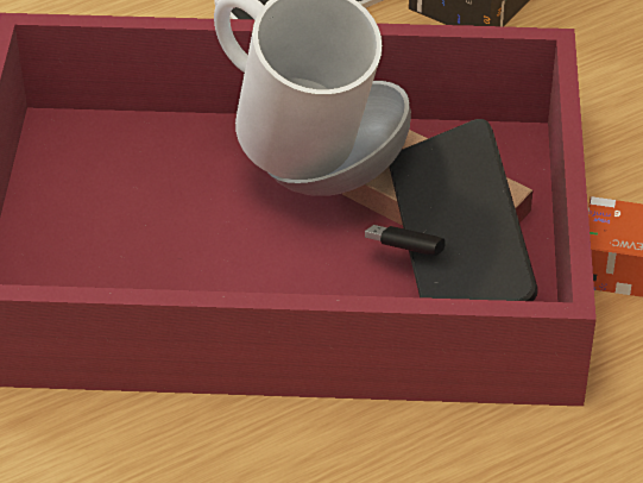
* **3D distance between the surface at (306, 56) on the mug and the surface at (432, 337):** 0.222 m
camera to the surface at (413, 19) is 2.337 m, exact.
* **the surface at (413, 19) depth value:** 2.337 m
